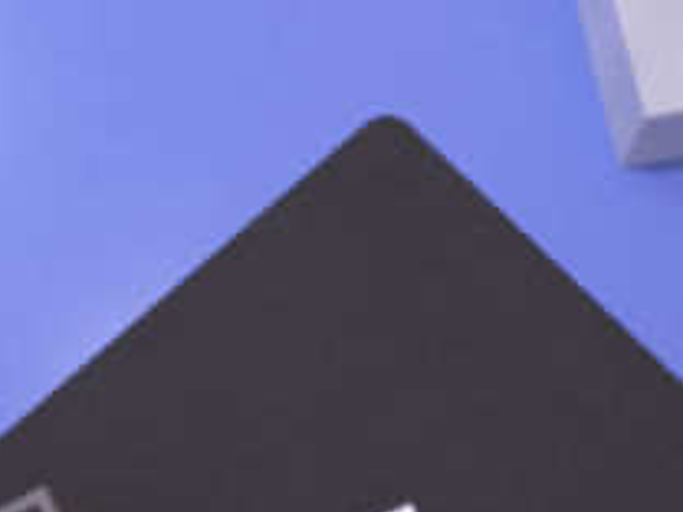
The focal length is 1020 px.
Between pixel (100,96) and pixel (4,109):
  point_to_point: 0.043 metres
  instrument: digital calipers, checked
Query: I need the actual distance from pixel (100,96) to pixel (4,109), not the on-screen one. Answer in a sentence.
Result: The vector from pixel (100,96) to pixel (4,109) has a length of 0.043 metres.
